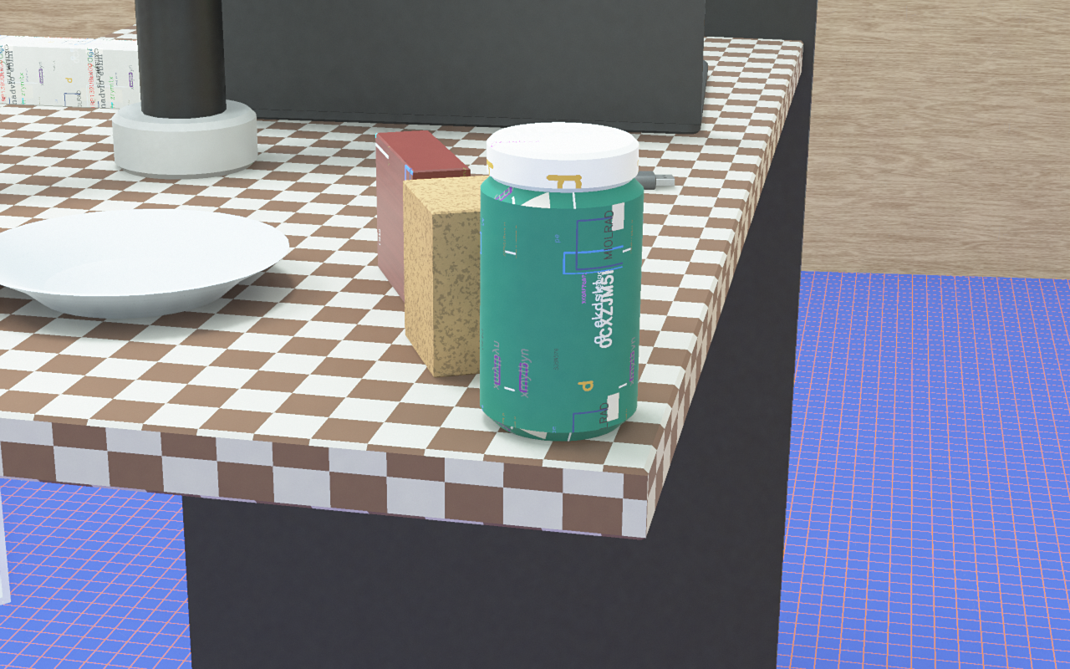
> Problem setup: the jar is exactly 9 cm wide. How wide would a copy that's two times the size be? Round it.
18 cm
